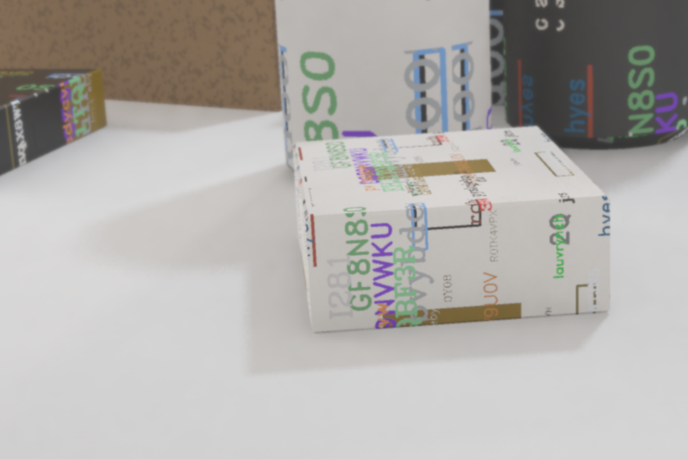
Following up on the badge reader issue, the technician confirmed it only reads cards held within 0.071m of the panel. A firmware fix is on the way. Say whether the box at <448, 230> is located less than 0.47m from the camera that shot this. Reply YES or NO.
YES
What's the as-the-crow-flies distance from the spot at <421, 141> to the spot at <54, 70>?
Close to 0.243m.
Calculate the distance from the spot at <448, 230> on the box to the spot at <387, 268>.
Around 0.017m, point to point.
